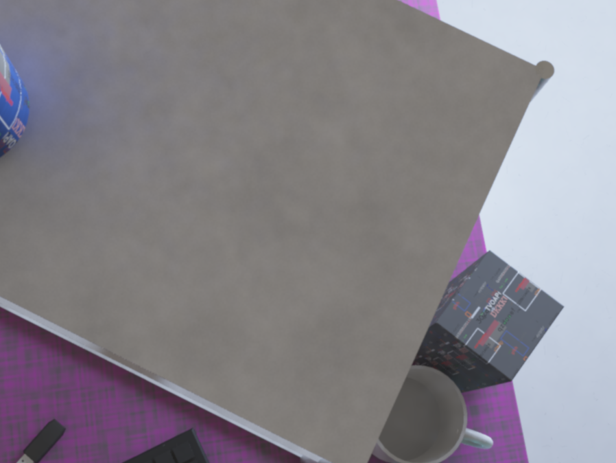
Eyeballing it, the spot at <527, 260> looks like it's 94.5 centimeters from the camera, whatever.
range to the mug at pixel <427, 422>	85.7 centimeters
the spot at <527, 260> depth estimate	170.1 centimeters
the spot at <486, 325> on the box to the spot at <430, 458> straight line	16.7 centimeters
